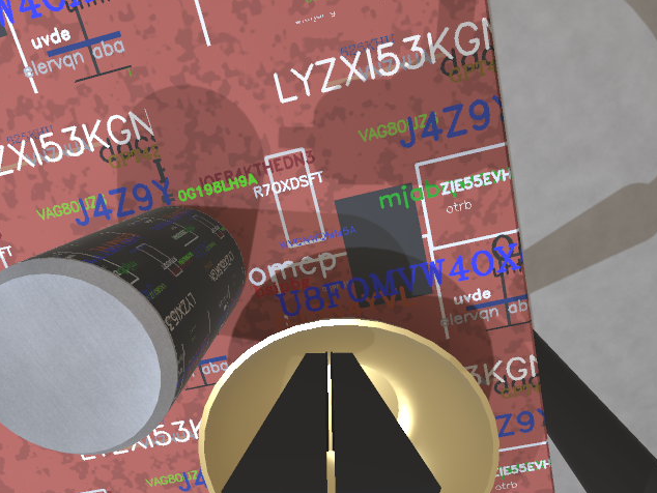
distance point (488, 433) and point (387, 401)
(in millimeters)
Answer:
62 millimeters
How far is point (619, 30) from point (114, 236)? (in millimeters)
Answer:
1133 millimeters
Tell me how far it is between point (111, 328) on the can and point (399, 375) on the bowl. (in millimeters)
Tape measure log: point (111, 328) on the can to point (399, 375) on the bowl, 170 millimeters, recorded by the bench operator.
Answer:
170 millimeters
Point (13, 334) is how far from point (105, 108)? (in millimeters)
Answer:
136 millimeters
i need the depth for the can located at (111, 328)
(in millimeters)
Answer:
141 millimeters
